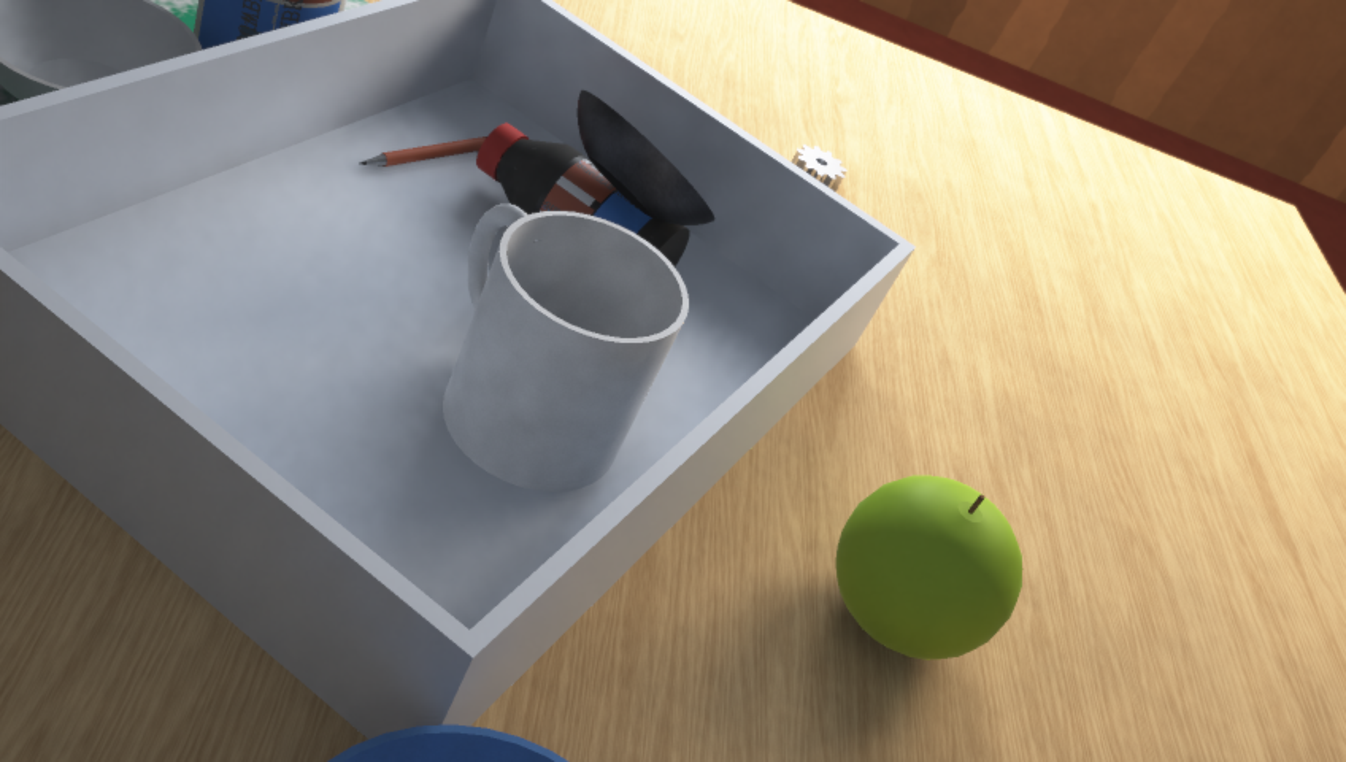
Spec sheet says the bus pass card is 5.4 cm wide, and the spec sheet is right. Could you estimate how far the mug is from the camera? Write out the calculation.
Actual size ≈ 8.0 cm
Edges: (475, 310), (644, 394)
Size in the image = √((644 - 475)² + (394 - 310)²) = 189 px
Focal length ≈ 1310 px
Depth = focal length · actual size / size in the image = 1310 · 8.0 / 189 = 55.4 cm
